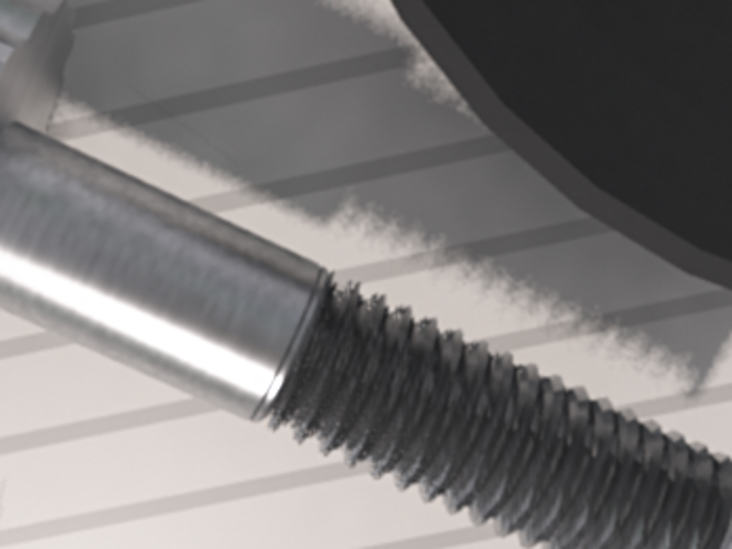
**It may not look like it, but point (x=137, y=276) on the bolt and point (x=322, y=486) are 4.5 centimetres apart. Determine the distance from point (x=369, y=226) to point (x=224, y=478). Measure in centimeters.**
Roughly 3.4 centimetres.

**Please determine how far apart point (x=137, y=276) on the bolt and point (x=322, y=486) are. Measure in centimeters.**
4.5 centimetres.

